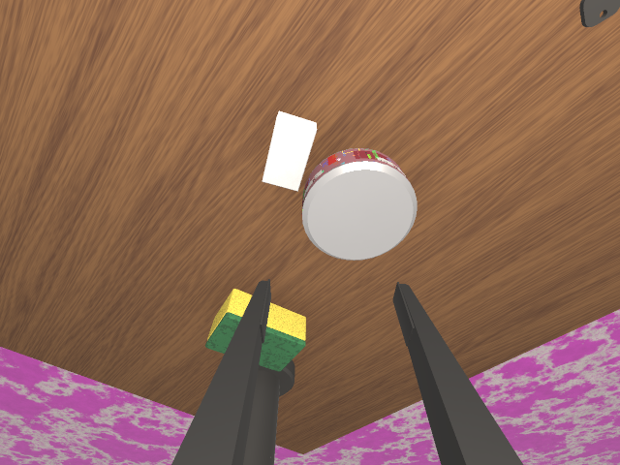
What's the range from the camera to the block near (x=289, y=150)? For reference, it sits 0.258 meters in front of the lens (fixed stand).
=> 0.258 meters
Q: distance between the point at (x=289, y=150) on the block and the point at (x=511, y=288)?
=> 0.342 meters
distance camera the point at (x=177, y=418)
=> 2.266 meters
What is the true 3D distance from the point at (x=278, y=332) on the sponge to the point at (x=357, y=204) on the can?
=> 0.199 meters
